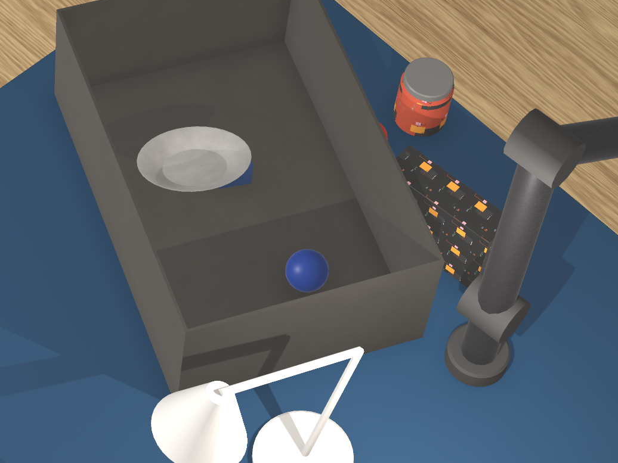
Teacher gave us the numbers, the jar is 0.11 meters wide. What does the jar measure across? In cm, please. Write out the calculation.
Actual size ~ 11.0 cm (from the question)
There's nothing to calculate: the width is 11.0 cm.
